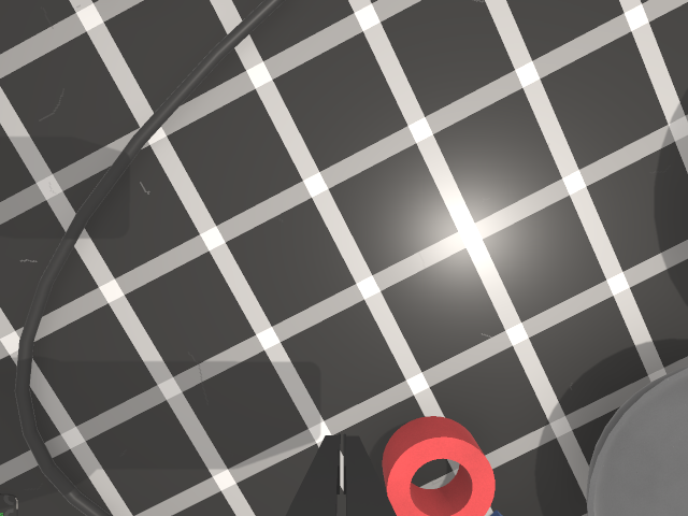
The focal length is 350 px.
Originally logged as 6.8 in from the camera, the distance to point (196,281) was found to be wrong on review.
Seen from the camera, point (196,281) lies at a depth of 7.2 in.
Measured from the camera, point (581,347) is 7.5 in away.
